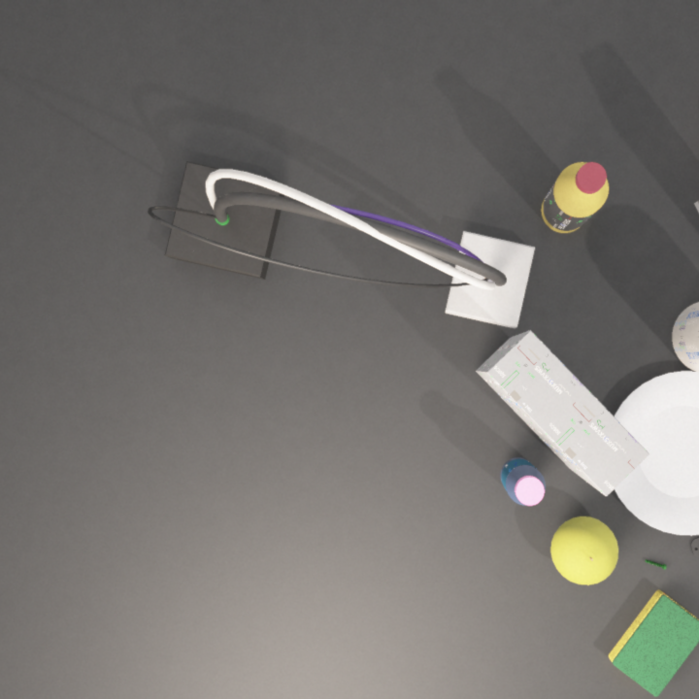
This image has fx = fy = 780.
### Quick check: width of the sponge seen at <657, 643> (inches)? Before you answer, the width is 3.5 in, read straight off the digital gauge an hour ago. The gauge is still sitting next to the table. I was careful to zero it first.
3.5 in.

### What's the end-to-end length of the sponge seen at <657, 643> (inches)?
About 5 in.

